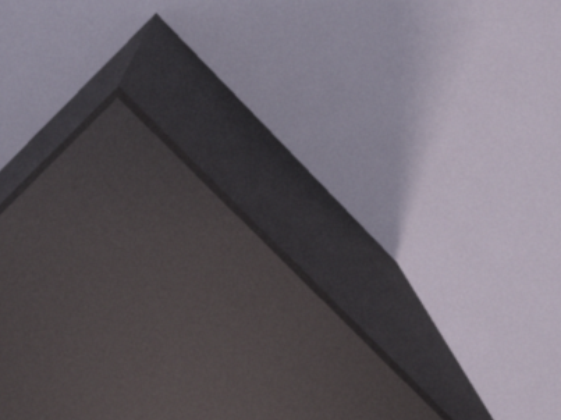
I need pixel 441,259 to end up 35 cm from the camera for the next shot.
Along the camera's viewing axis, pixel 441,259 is 21 cm out.
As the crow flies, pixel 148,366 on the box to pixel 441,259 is 12 cm.
